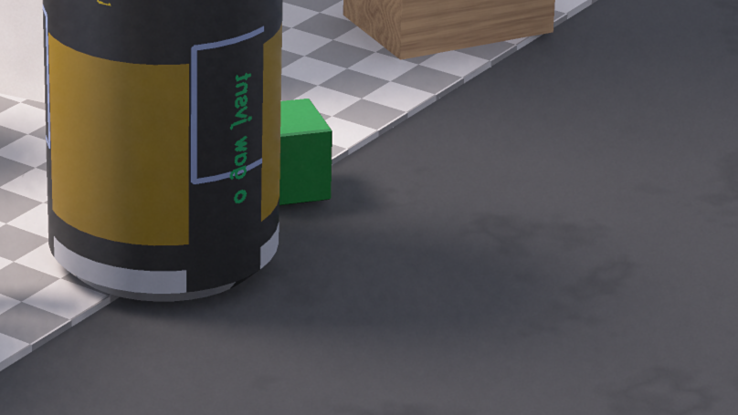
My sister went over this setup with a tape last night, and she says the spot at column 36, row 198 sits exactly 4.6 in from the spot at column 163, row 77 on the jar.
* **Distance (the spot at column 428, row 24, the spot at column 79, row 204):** 8.7 in
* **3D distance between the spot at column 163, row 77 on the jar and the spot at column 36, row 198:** 4.6 in
